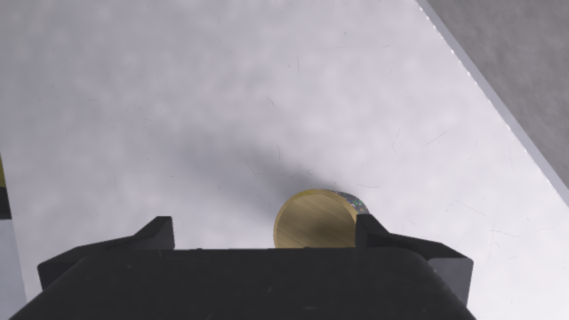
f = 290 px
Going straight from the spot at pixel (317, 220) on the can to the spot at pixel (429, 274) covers 12.7 cm.
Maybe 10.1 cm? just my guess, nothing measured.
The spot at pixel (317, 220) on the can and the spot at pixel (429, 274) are 12.7 cm apart.
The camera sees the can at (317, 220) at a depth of 19.9 cm.
